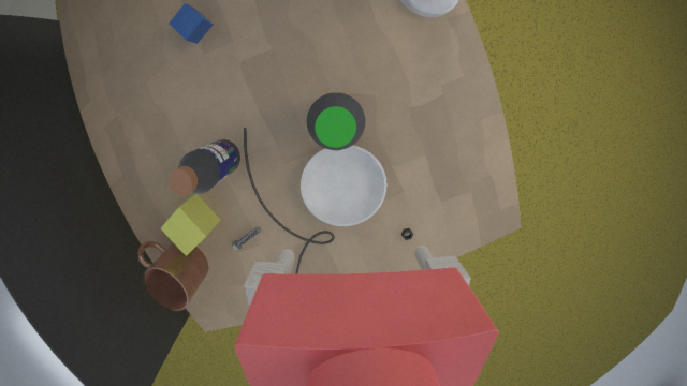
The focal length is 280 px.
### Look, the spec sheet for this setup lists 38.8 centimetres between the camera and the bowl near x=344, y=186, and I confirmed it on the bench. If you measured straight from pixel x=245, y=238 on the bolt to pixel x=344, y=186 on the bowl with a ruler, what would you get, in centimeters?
17.2 centimetres

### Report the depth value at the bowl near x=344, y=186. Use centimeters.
38.8 centimetres

